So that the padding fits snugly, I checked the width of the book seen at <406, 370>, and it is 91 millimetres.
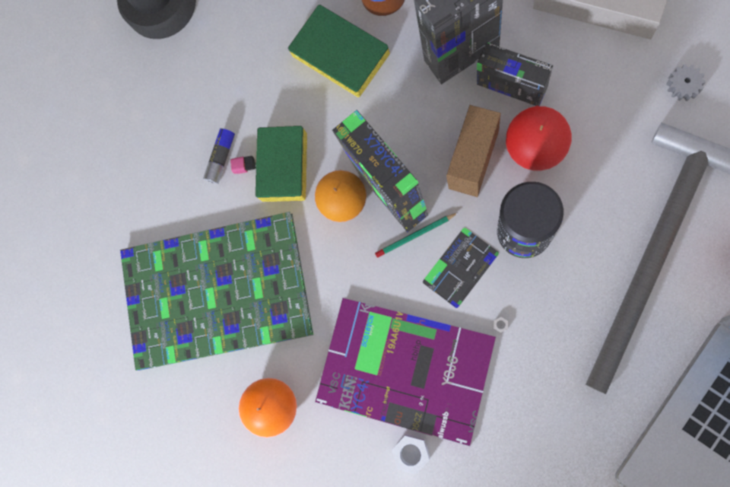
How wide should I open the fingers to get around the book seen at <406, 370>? 91 millimetres
